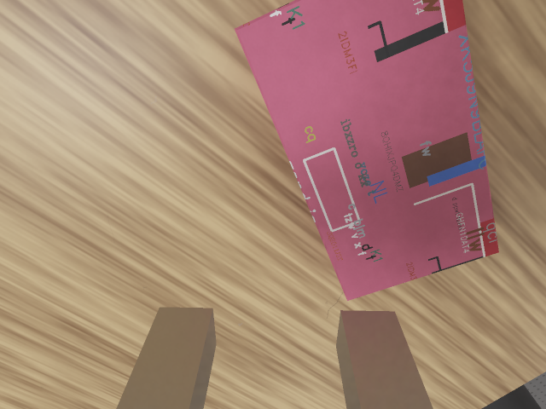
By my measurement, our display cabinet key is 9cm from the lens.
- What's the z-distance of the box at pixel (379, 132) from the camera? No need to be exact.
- Roughly 13cm.
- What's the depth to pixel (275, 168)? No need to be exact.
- Roughly 16cm.
